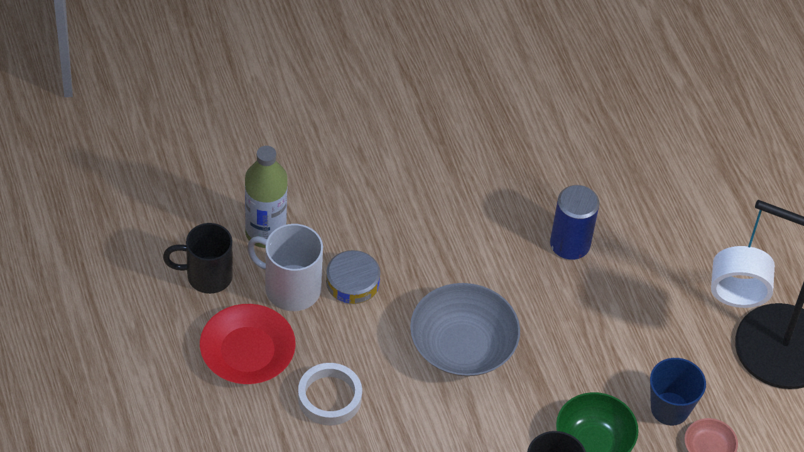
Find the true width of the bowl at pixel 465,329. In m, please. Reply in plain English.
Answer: The width across the bowl at pixel 465,329 works out to 0.17 m.
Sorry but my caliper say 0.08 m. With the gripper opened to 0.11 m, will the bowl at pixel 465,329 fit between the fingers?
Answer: Yes.
